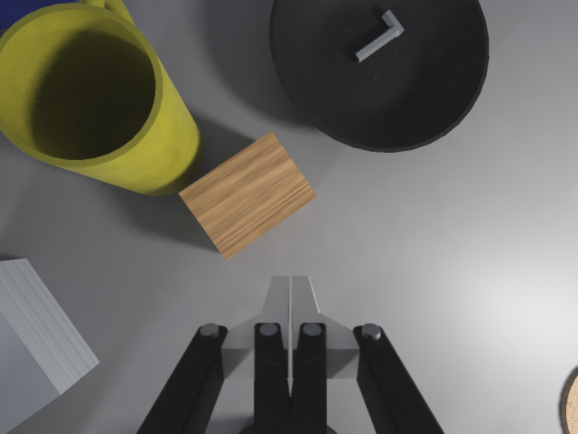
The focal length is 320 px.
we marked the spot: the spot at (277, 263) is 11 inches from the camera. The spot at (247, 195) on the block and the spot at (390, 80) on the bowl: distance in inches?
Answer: 6.9 inches
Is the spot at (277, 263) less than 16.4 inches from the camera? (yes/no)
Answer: yes
